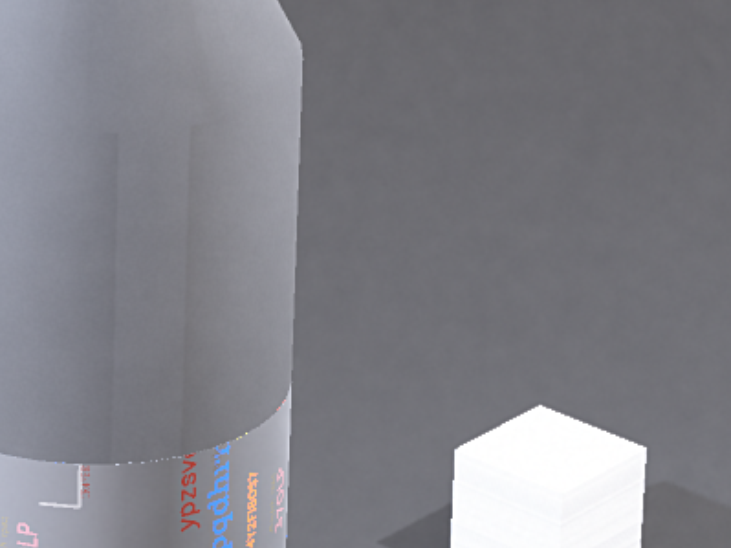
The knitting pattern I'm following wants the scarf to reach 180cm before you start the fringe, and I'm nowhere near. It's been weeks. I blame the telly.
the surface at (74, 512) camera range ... 132cm
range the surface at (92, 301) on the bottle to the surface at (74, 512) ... 5cm
